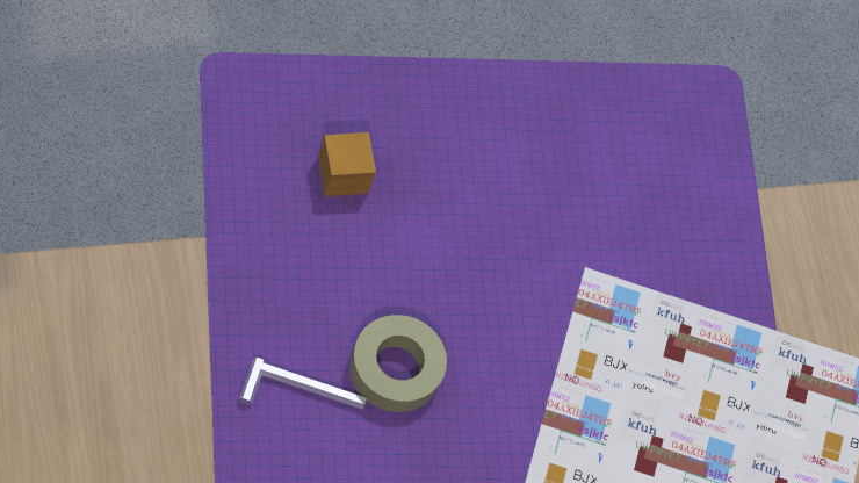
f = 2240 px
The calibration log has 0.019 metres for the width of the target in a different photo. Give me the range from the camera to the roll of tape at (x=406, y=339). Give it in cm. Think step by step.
Physical size: about 6.0 cm
Opposite edges: (356, 342), (439, 384)
Size in the image = sqrt((439 - 356)^2 + (384 - 342)^2) = 93 px
Distance = focal length * physical size / size in the image = 2240 * 6.0 / 93 = 144.5 cm
